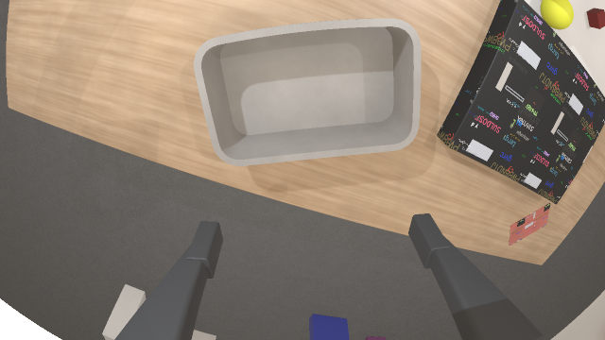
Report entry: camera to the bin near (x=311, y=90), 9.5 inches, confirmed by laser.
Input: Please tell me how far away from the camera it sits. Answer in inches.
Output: 9.5
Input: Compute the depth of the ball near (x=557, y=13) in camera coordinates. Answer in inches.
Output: 6.3
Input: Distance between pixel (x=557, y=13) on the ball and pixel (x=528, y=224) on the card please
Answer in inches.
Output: 12.5
